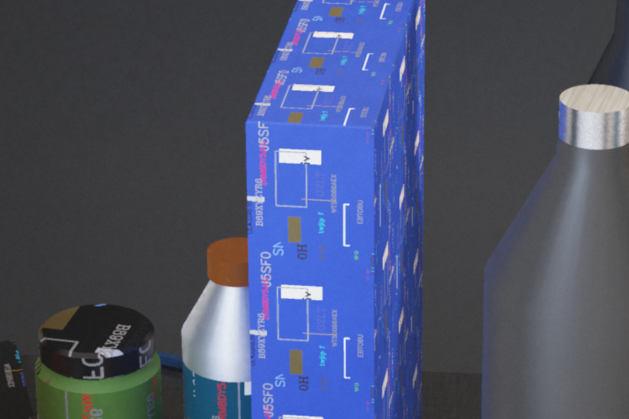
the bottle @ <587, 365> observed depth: 45.1 in.
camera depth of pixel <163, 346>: 77.3 in.
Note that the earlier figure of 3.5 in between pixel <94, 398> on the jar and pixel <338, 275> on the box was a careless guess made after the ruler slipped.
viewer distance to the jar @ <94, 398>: 54.5 in.
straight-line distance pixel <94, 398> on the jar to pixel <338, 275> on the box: 7.8 in.
